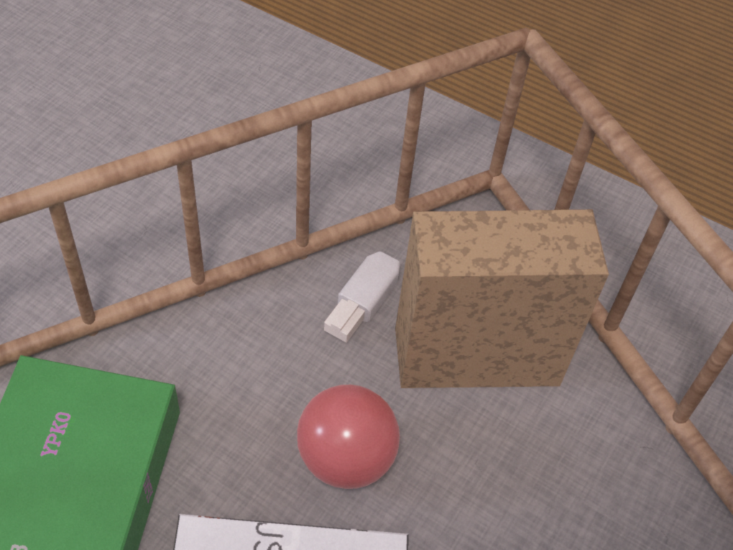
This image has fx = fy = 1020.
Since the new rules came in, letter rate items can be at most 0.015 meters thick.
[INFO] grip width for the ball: 0.039 meters
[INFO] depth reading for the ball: 0.375 meters
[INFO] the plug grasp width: 0.018 meters
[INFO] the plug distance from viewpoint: 0.444 meters
